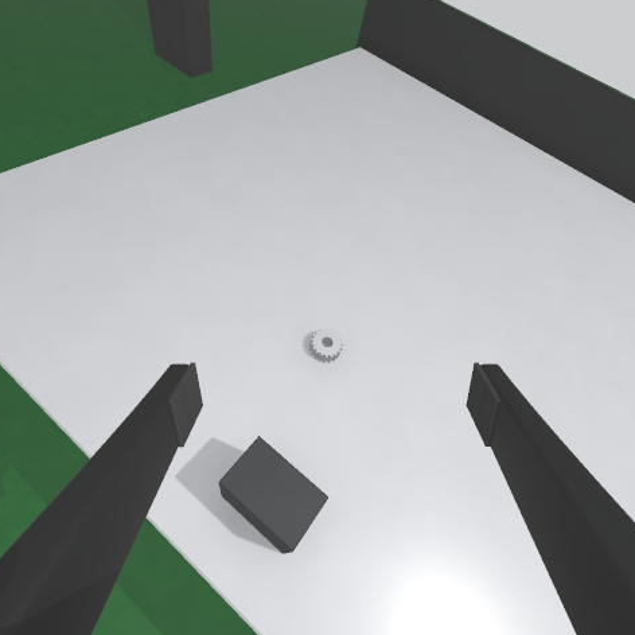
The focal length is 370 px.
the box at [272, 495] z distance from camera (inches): 11
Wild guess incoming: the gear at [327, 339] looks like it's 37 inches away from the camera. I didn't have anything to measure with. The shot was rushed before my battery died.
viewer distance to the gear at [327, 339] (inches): 17
